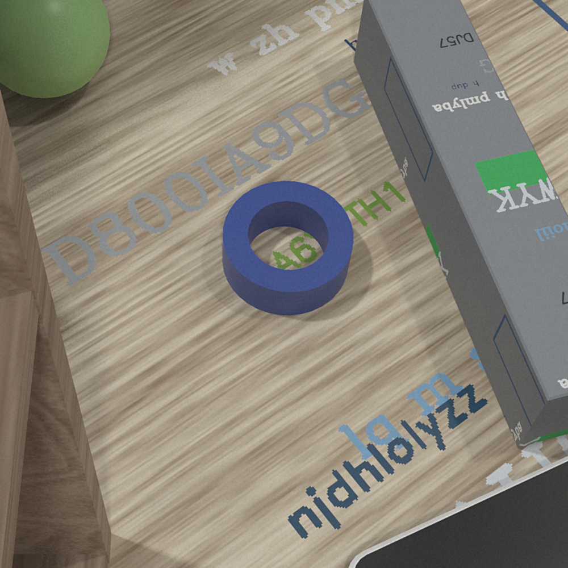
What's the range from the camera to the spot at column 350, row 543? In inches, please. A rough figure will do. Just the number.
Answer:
16
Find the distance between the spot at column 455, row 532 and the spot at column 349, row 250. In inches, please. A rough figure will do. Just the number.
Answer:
5
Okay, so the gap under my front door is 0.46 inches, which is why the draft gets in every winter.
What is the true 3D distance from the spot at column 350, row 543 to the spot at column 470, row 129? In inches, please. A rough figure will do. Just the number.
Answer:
7
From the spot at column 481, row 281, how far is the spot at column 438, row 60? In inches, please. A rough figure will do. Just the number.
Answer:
4
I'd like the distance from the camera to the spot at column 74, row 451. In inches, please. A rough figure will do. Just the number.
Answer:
12
